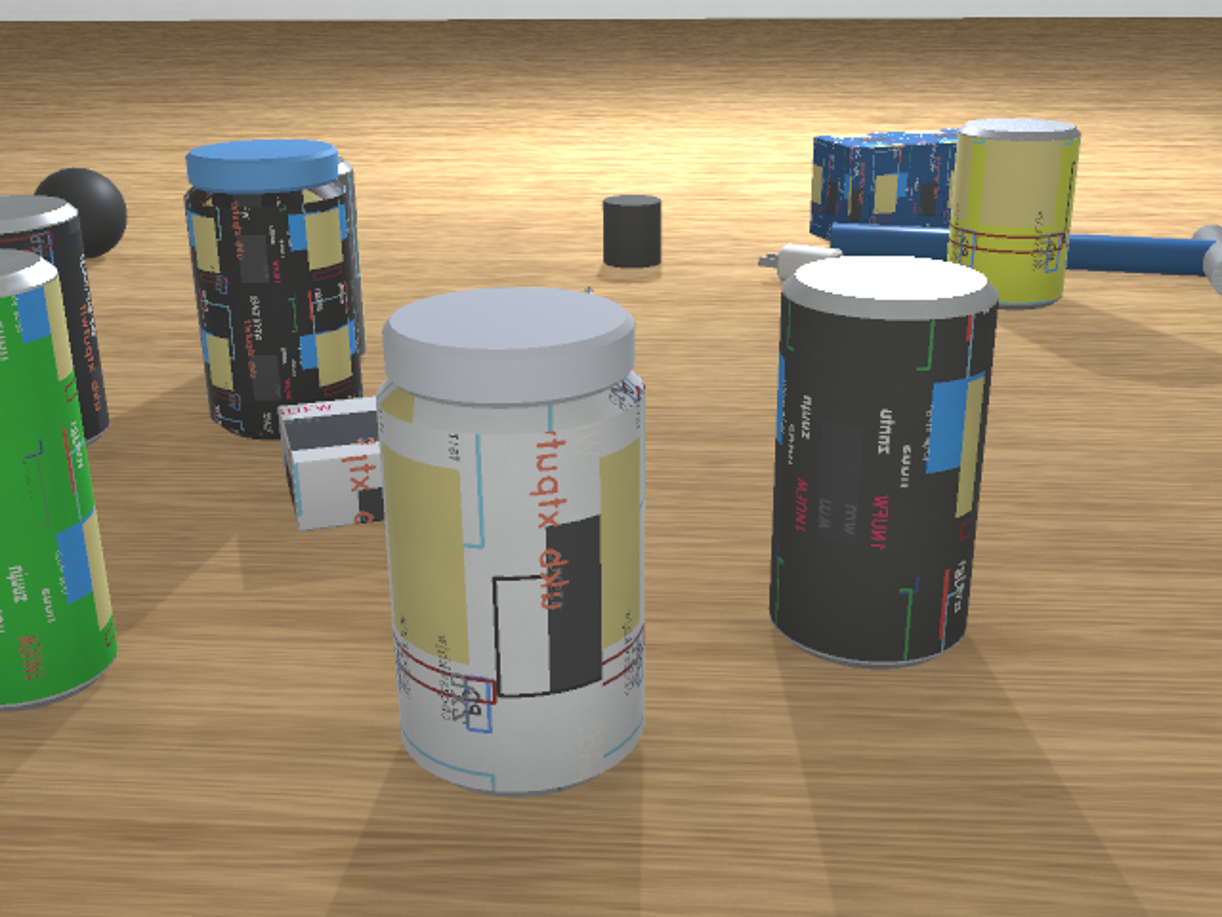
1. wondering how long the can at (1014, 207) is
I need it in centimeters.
11.7
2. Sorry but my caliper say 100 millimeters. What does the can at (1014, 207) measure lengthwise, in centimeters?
10
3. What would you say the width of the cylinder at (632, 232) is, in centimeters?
3.5
